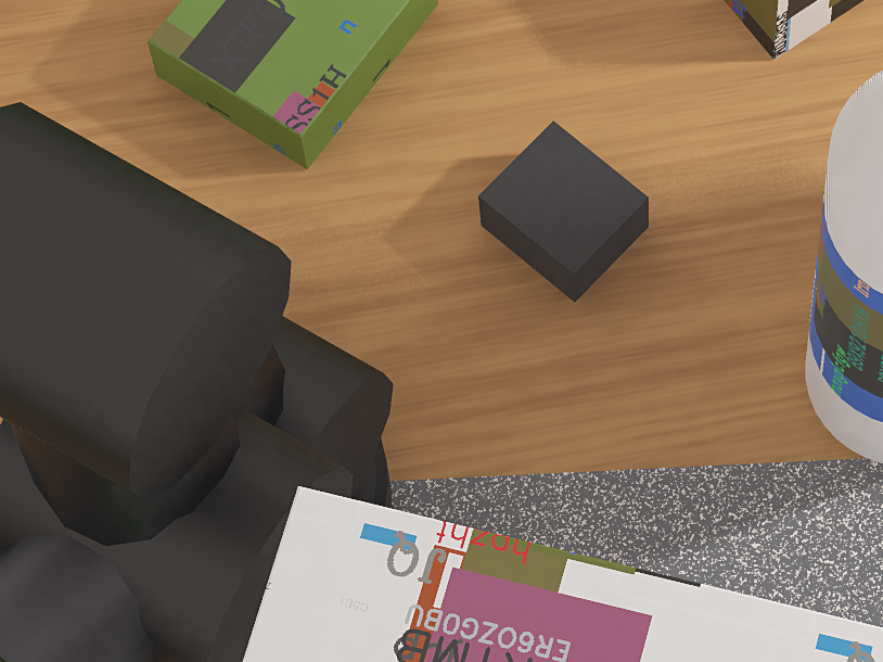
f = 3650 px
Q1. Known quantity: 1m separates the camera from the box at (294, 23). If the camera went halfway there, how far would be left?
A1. 0.5m

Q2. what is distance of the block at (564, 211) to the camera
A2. About 1m

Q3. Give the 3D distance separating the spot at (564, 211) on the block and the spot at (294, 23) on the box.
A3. About 0.1m

